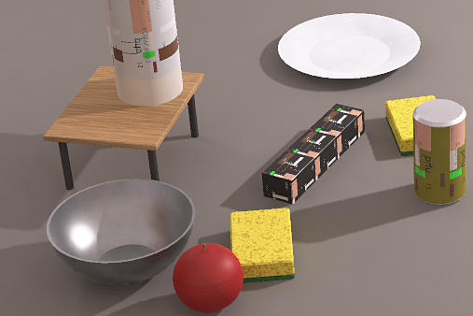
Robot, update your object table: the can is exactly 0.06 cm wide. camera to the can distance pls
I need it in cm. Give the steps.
0.06 cm can't be right, so I'll go by the picture.
Physical size ≈ 6.4 cm
Edge pixels: (413, 152), (465, 152)
Apparent size = 465 - 413 = 52 px
Focal length ≈ 1350 px
Distance = focal length × physical size / apparent size = 1350 × 6.4 / 52 = 166.2 cm
